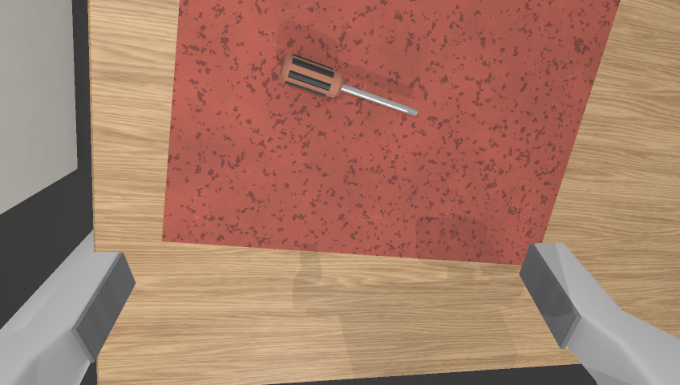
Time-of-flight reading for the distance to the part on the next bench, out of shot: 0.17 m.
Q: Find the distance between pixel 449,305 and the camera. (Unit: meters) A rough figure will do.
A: The depth of pixel 449,305 is 0.44 m.
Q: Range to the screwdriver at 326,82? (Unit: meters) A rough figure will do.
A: The camera is separated from the screwdriver at 326,82 by 0.32 m.
